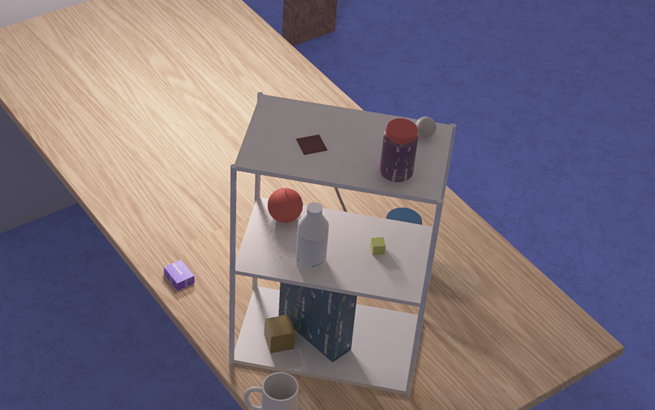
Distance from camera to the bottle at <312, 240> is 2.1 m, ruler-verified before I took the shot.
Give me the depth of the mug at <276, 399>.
2.15 m.
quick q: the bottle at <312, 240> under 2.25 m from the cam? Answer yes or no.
Yes.
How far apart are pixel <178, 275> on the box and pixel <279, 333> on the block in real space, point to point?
0.27 m.
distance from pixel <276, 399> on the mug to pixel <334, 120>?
0.5 m.
